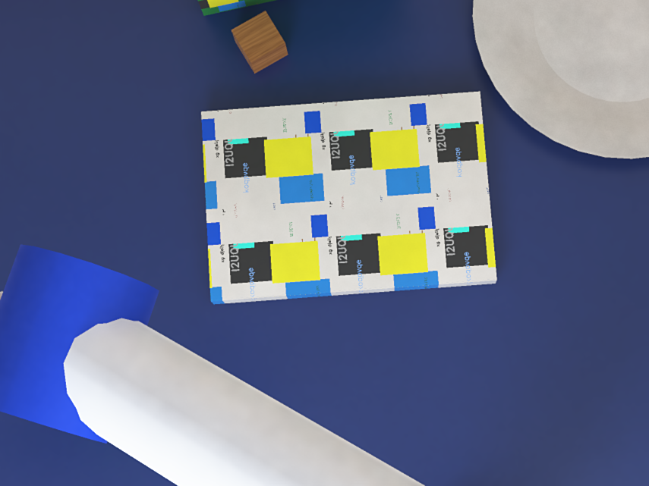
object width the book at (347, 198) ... 0.17 m
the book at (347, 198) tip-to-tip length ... 0.24 m
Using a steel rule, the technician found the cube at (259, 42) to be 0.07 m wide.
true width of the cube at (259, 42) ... 0.07 m
